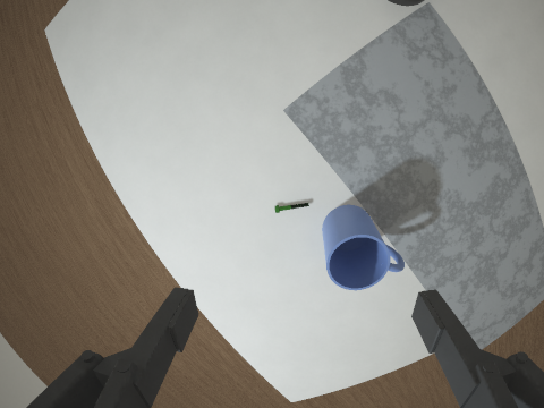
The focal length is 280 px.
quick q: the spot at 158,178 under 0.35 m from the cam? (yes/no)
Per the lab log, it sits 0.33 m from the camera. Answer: Yes
